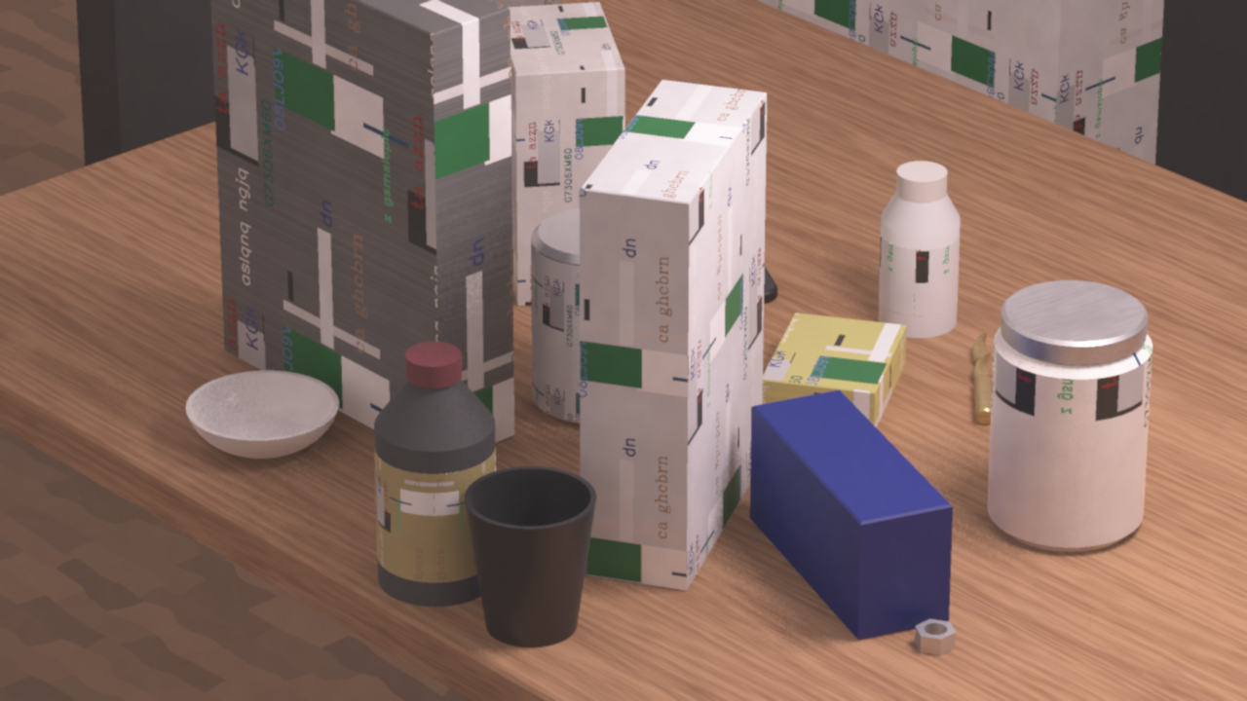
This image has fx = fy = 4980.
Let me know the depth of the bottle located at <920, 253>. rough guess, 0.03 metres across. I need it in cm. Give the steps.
True size ≈ 4.6 cm
Endpoints: (881, 248), (959, 250)
Size in the image = sqrt((959 - 881)^2 + (250 - 248)^2) = 78 px
Distance from the camera = focal length * true size / size in the image = 4980 * 4.6 / 78 = 293.7 cm
